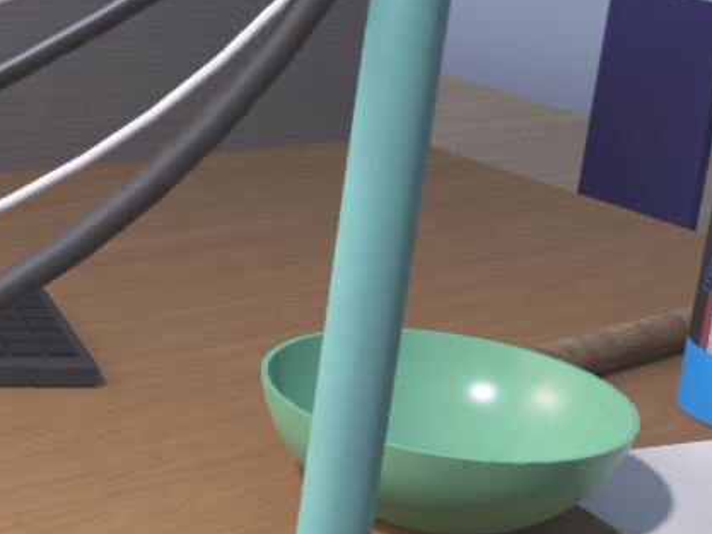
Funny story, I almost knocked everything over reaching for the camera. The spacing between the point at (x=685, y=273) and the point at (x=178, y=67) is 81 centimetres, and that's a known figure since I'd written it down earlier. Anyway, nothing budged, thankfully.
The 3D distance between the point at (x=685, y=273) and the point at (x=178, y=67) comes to 81 centimetres.
